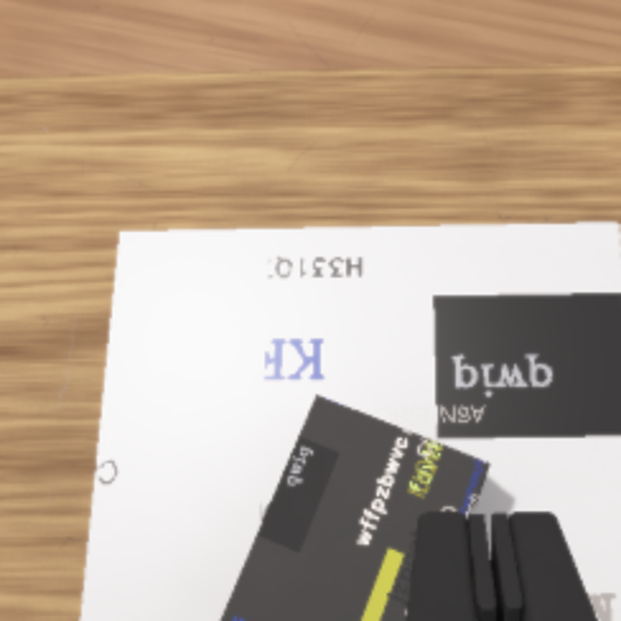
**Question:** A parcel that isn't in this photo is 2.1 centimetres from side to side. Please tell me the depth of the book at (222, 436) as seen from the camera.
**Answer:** 28.9 centimetres

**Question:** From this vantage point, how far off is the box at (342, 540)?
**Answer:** 25.6 centimetres

